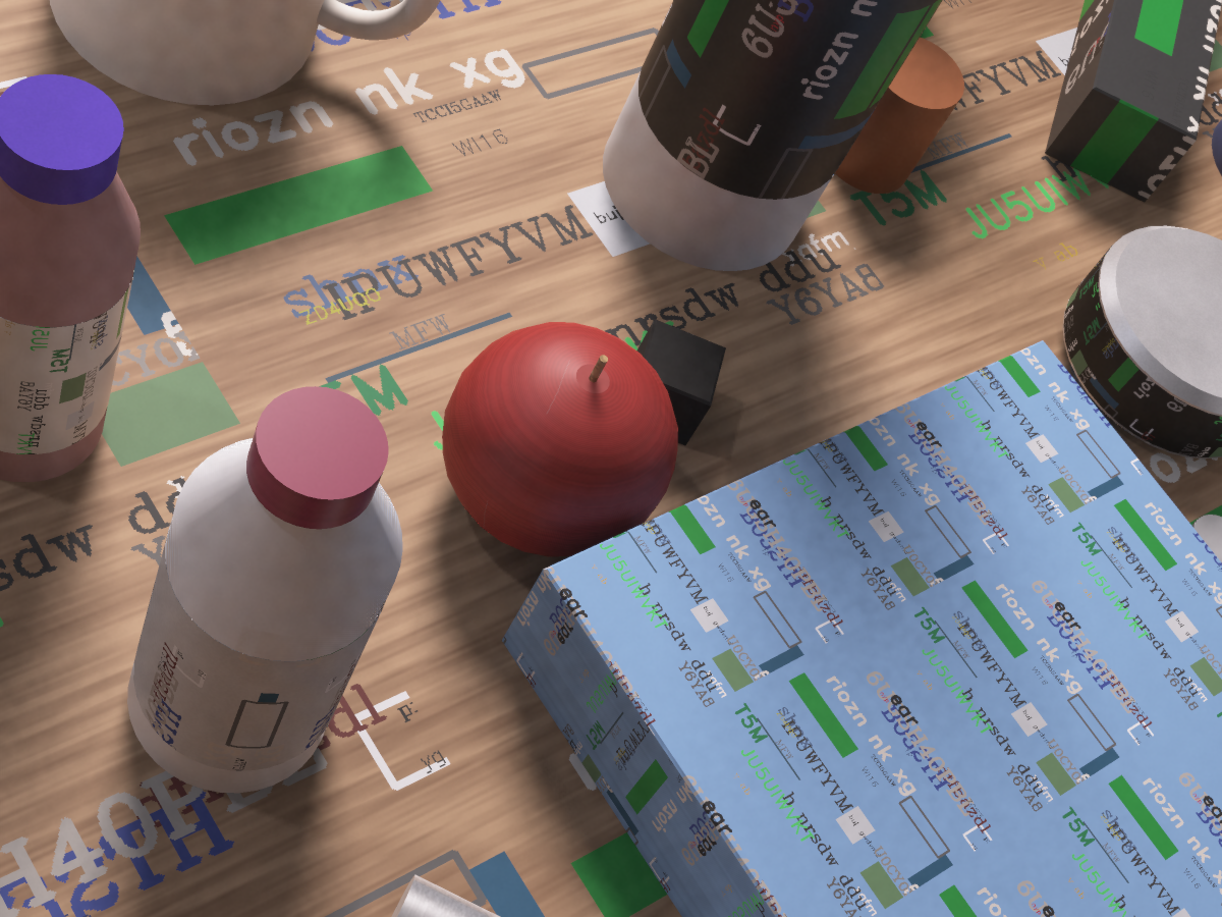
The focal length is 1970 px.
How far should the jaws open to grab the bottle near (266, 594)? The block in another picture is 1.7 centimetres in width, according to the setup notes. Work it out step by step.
Depth ~ 47.3 cm
Edges: (165, 543), (369, 634)
Size in pixels = sqrt((369 - 165)**2 + (634 - 543)**2) = 223 px
Actual size = depth * size in pixels / focal length = 47.3 * 223 / 1970 = 5.4 cm
